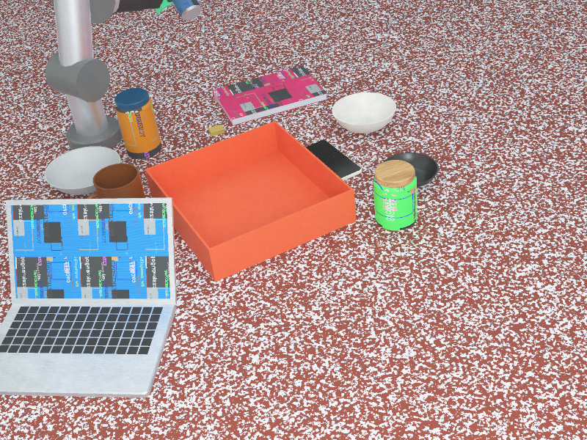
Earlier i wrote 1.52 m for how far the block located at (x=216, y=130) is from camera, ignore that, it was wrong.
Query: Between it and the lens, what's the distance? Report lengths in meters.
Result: The block located at (x=216, y=130) sits 1.94 m from the camera.
